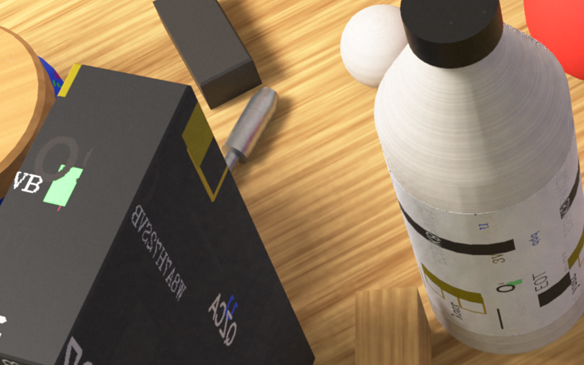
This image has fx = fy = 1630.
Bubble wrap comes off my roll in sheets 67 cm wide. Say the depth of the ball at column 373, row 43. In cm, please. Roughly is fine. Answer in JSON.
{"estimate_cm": 67}

